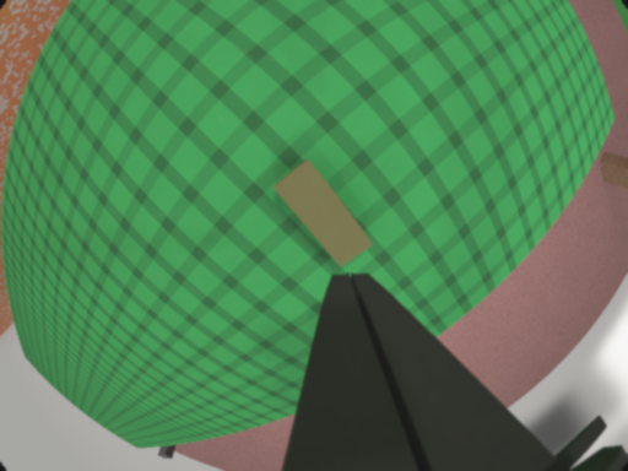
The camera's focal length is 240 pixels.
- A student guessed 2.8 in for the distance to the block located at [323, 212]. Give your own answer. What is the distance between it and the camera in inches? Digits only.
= 6
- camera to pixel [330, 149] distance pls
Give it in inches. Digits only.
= 5.9
